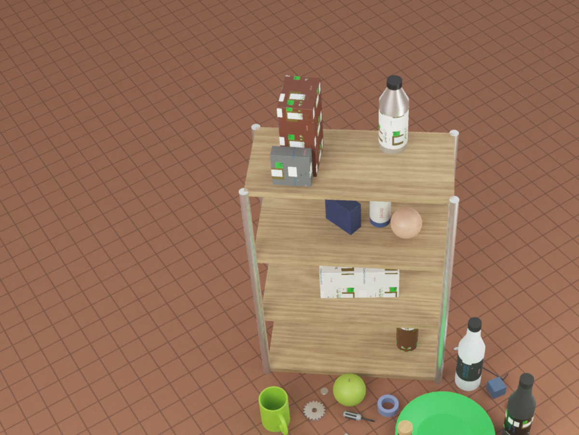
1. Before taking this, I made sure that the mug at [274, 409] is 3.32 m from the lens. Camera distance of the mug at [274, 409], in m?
3.32 m
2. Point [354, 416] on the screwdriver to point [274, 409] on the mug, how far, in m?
0.27 m
